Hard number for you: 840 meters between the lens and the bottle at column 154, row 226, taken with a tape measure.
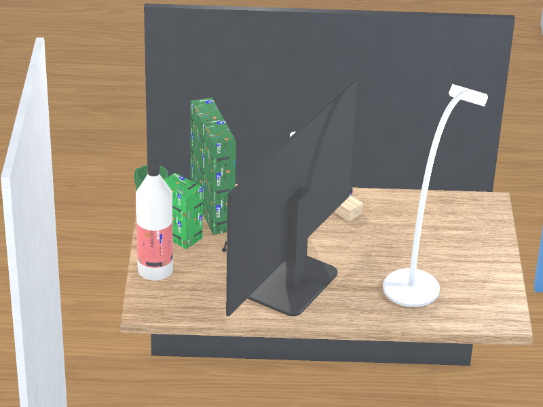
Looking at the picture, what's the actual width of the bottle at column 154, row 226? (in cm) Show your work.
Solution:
840 meters can't be right, so I'll go by the picture.
Depth ≈ 406.6 cm
Edge pixels: (136, 222), (172, 221)
Apparent size = √((172 - 136)² + (222 - 221)²) = 36 px
Focal length ≈ 1680 px
True size = depth · apparent size / focal length = 406.6 · 36 / 1680 = 8.7 cm
